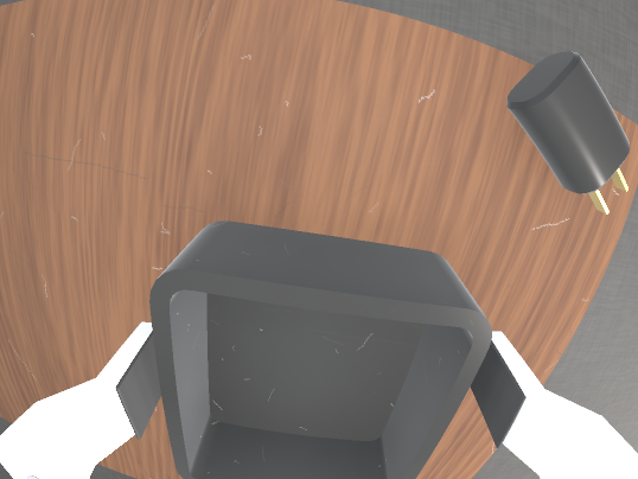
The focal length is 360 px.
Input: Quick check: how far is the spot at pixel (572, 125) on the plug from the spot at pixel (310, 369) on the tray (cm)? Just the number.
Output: 12.8
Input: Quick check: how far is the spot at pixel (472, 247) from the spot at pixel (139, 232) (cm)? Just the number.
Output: 12.3
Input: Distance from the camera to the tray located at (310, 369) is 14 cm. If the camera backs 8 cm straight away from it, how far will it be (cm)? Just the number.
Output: 22
